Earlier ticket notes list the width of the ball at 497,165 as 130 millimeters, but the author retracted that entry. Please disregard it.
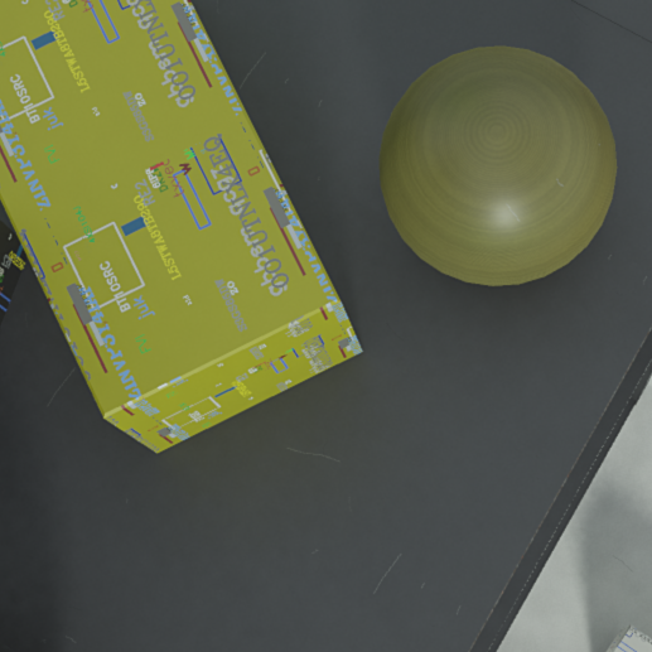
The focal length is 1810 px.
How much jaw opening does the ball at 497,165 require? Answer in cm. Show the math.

Depth ≈ 49.2 cm
Edge pixels: (385, 199), (611, 131)
Apparent size = √((611 - 385)² + (199 - 131)²) = 236 px
Physical size = depth · apparent size / focal length = 49.2 · 236 / 1810 = 6.4 cm
